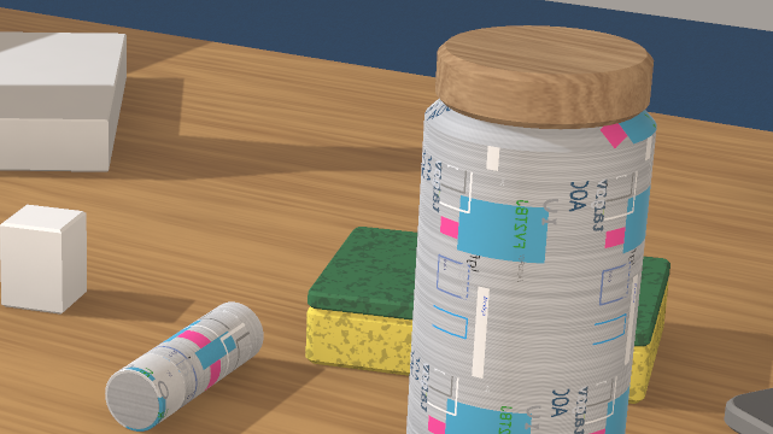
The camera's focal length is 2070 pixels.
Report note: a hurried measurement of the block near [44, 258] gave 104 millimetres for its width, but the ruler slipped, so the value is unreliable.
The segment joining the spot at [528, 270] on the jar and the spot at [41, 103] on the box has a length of 406 millimetres.
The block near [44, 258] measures 32 millimetres across.
